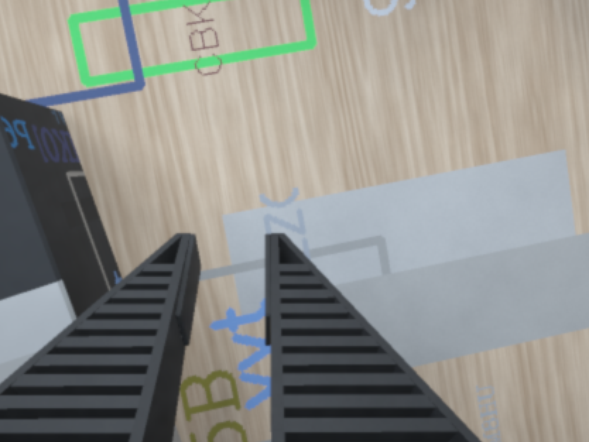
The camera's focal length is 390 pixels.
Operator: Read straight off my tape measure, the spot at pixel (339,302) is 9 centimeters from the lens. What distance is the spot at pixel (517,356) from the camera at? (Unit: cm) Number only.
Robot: 15.7
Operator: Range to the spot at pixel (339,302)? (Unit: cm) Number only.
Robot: 9
